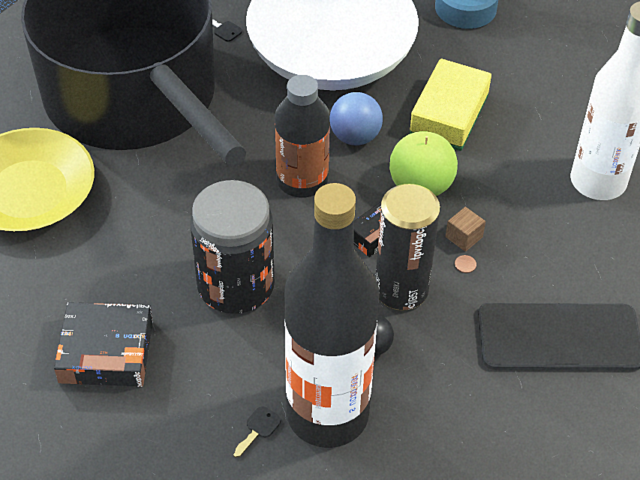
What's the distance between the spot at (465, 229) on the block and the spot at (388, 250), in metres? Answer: The distance is about 0.128 m.
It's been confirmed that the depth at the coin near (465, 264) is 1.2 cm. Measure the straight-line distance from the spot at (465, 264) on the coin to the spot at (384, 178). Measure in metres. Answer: I get 0.139 m.
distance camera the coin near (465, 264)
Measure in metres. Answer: Roughly 1.244 m. The 1.2 cm figure must have the wrong number or unit.
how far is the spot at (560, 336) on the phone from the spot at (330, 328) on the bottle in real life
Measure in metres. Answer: Roughly 0.309 m.
